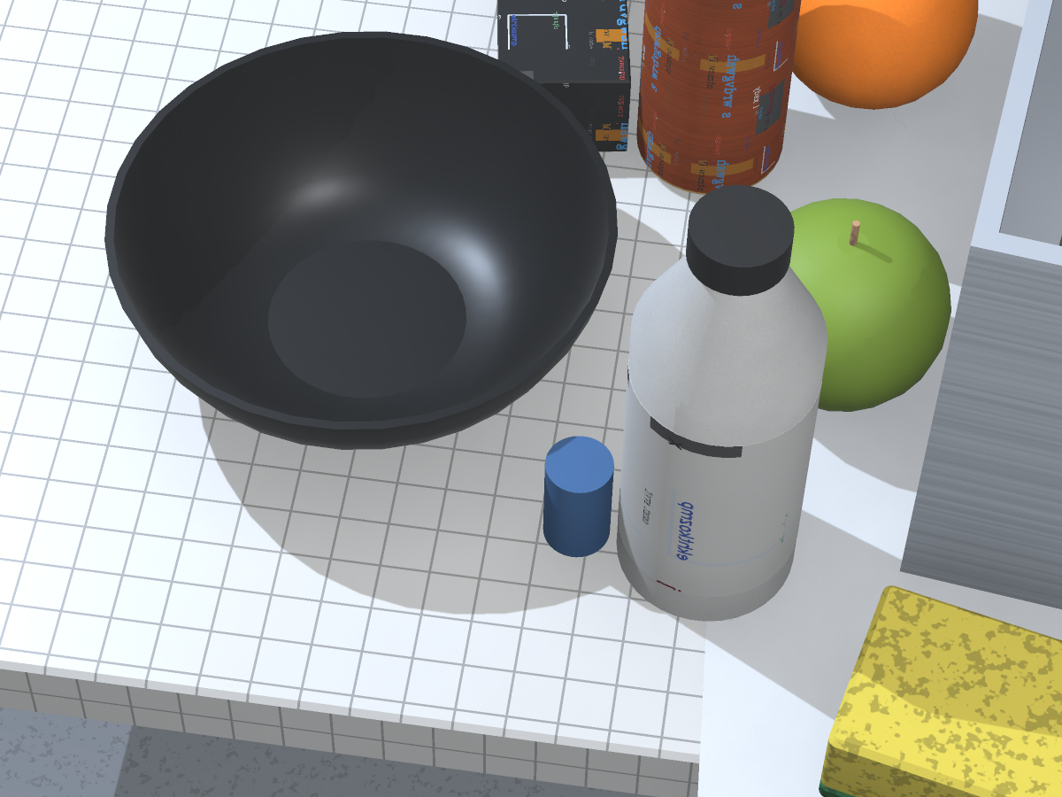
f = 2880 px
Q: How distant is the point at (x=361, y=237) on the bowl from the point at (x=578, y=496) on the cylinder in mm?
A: They're about 153 millimetres apart.
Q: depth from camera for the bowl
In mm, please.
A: About 1015 millimetres from the camera.
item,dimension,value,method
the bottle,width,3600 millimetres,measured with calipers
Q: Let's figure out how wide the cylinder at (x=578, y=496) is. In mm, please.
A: Something like 22 millimetres.
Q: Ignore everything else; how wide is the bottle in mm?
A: That 3600 millimetres doesn't fit this picture. I'd estimate 57 millimetres.
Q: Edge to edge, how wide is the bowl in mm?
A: Around 168 millimetres across.
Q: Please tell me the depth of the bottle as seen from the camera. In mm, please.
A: The depth is 836 millimetres.
